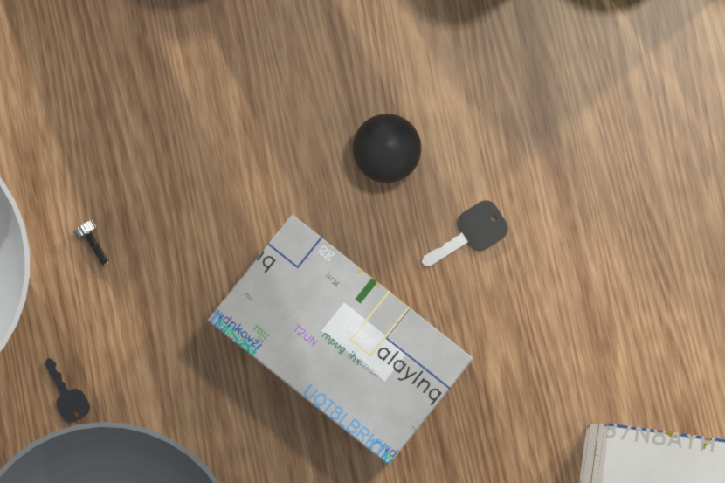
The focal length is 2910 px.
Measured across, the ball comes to 0.04 m.
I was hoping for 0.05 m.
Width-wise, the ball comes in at 0.04 m.
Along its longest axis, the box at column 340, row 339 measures 0.14 m.
